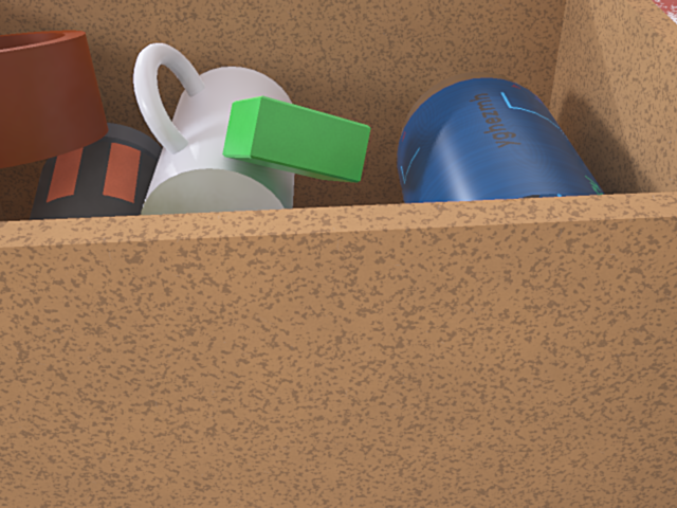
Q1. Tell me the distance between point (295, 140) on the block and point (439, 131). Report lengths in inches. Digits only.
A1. 2.9

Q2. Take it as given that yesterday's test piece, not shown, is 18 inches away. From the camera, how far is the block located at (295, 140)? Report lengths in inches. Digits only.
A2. 11.5

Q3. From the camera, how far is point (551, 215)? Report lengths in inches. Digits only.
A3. 7.5

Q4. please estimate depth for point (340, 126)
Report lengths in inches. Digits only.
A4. 11.8

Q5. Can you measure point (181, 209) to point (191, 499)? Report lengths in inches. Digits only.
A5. 5

